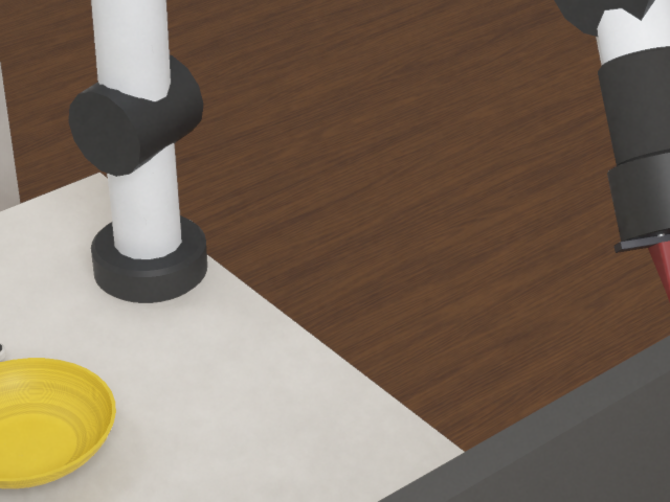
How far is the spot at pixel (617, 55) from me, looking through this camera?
approximately 1.196 m
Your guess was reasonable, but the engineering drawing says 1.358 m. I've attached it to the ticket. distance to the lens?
1.358 m
